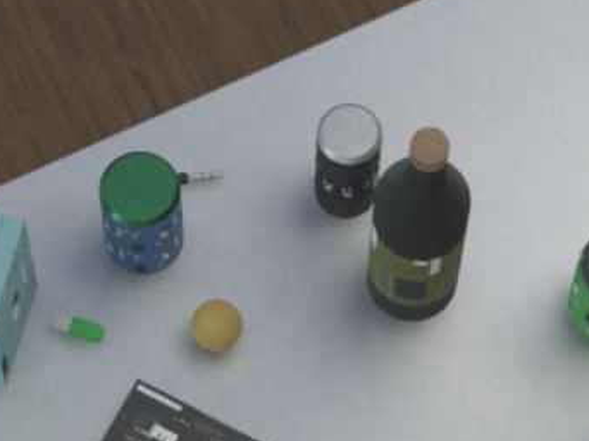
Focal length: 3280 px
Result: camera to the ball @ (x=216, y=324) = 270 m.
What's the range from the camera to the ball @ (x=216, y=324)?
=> 270 m can't be right. It looks like about 269 cm.
